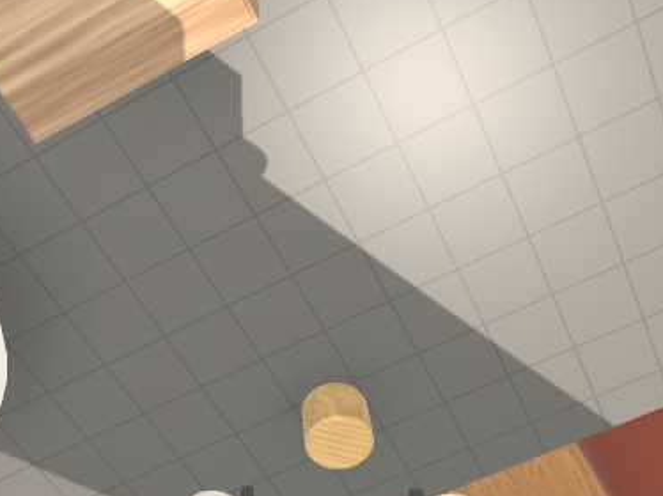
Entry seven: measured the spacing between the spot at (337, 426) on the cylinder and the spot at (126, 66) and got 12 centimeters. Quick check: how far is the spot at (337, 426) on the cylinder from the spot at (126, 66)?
12 centimeters
